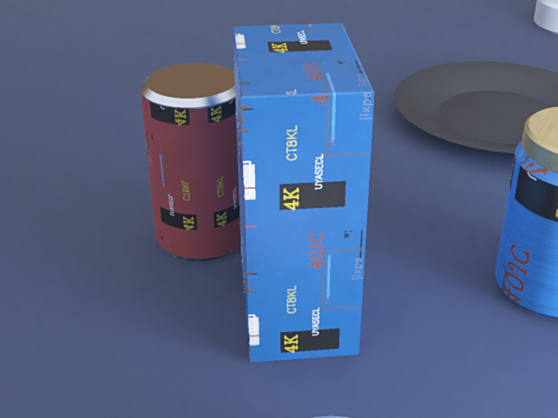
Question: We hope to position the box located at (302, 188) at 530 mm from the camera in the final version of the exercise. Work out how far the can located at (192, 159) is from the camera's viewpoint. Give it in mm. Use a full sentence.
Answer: The can located at (192, 159) has a depth from the camera of 512 mm.

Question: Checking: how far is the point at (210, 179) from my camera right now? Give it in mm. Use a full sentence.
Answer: The distance from the camera to the point at (210, 179) is 522 mm.

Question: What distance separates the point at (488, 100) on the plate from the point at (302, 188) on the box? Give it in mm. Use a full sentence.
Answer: The distance from the point at (488, 100) on the plate to the point at (302, 188) on the box is 414 mm.

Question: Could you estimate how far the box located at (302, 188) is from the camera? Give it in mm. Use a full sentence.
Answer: The z-distance from the camera to the box located at (302, 188) is 413 mm.

